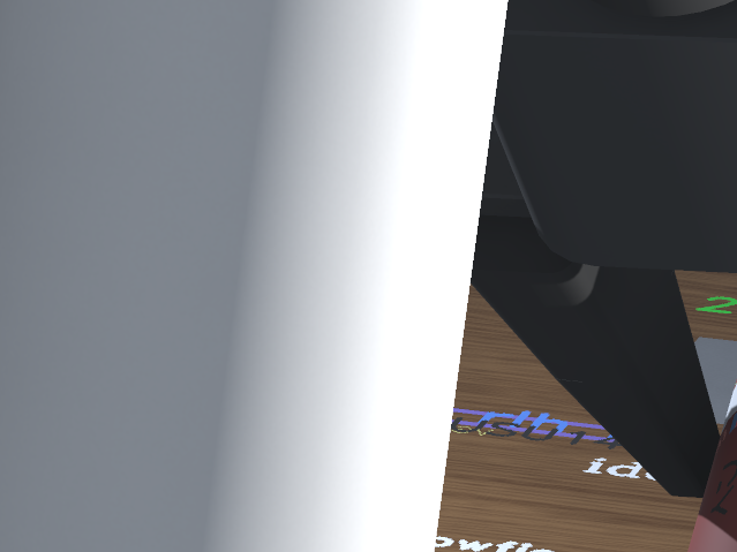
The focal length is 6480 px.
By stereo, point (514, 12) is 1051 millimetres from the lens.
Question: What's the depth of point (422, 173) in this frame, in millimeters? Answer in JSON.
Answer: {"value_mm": 900}

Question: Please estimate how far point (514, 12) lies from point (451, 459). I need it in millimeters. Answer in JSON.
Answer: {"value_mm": 764}

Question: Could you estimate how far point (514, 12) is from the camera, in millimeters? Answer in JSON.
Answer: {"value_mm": 1051}

